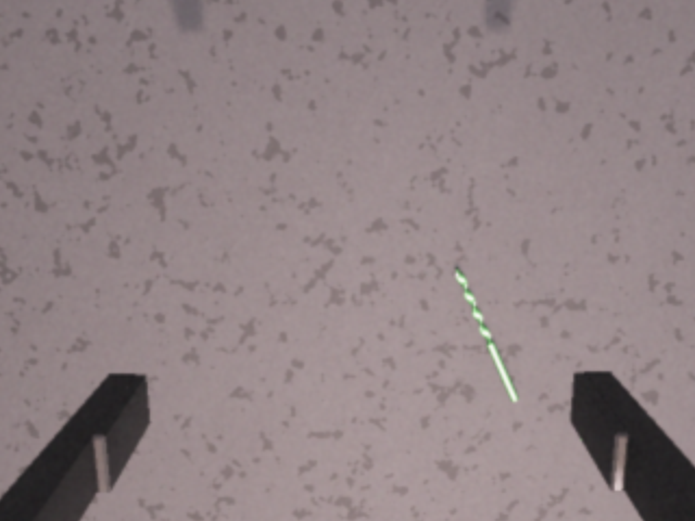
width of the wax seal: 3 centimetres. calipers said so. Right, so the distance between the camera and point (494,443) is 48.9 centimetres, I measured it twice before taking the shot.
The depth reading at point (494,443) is 48.9 centimetres.
